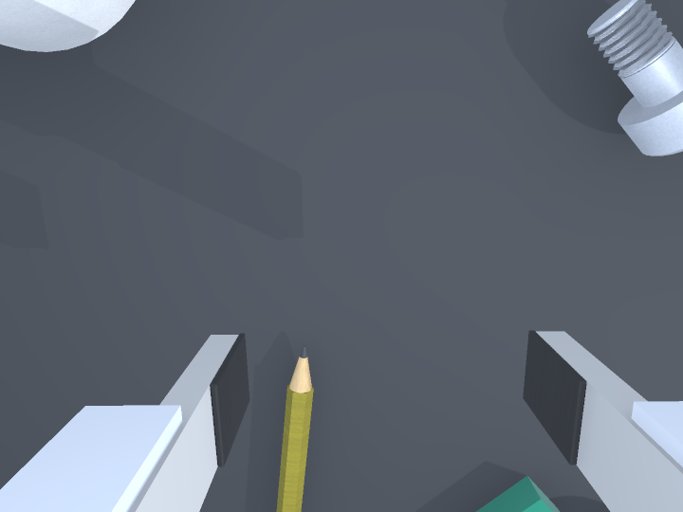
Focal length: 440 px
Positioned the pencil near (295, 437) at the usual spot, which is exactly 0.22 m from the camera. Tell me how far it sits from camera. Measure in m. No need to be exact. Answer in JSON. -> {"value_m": 0.22}
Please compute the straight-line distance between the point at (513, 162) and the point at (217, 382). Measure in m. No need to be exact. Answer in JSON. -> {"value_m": 0.16}
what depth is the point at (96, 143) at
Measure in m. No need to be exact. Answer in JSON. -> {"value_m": 0.2}
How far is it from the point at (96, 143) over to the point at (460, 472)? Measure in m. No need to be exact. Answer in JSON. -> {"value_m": 0.25}
